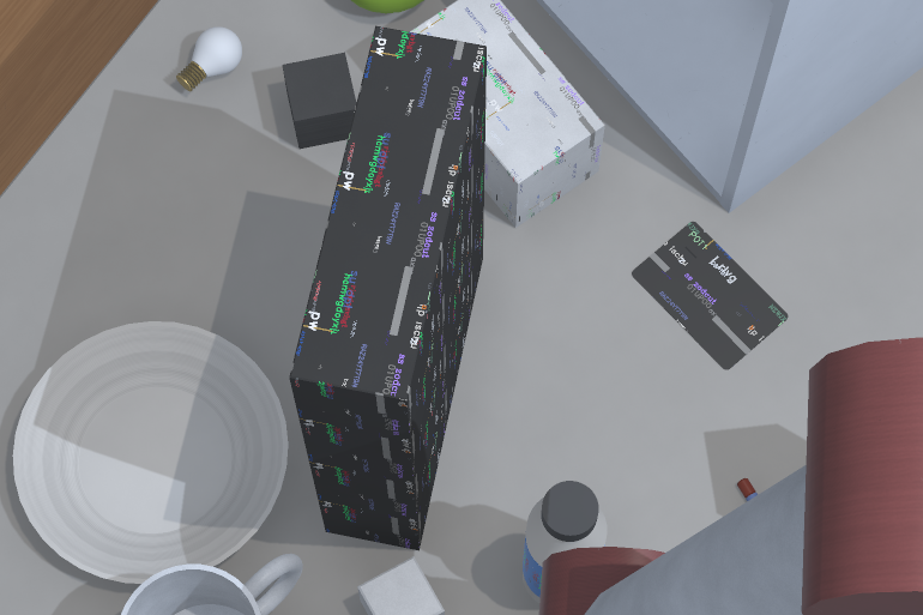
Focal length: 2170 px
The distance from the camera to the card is 1.33 m.
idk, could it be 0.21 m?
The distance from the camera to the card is 1.33 m.
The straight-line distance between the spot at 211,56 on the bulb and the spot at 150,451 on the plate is 0.25 m.
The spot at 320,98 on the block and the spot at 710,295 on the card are 0.27 m apart.
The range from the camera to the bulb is 1.36 m.
